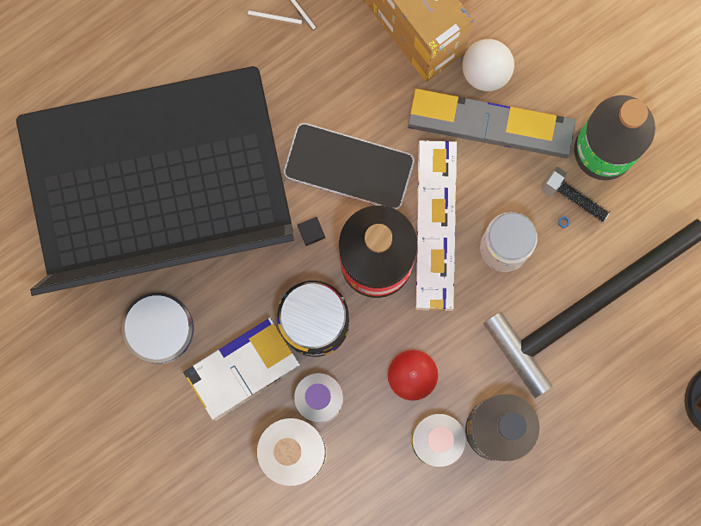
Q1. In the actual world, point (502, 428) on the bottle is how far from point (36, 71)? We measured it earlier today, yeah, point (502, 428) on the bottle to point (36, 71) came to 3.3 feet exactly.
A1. 3.3 feet

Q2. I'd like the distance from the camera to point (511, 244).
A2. Depth: 11.2 feet.

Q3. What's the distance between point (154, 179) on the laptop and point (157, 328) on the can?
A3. It comes to 0.8 feet.

